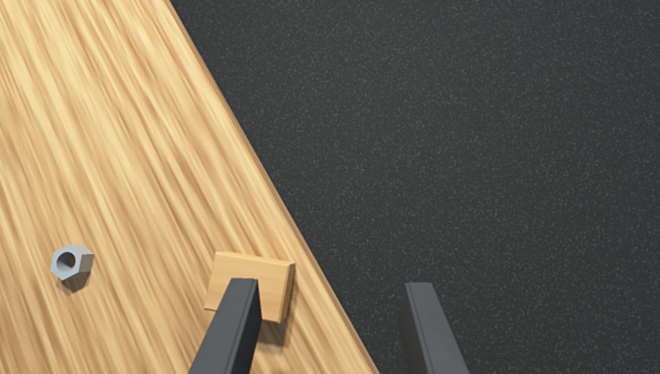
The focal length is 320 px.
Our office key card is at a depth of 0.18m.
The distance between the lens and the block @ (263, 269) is 0.155m.
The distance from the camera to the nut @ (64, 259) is 0.177m.
